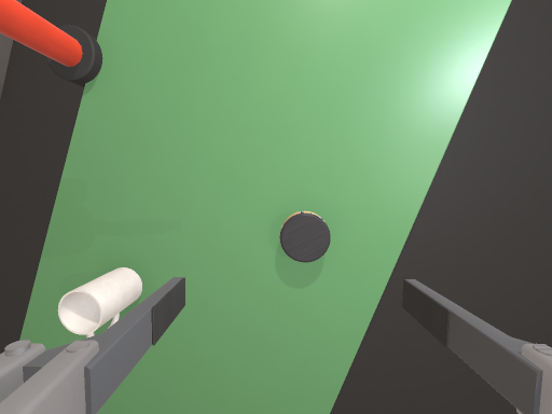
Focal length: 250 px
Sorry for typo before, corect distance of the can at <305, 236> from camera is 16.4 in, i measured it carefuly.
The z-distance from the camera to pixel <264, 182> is 17.6 in.
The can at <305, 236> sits 16.4 in from the camera.
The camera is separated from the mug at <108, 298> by 15.7 in.
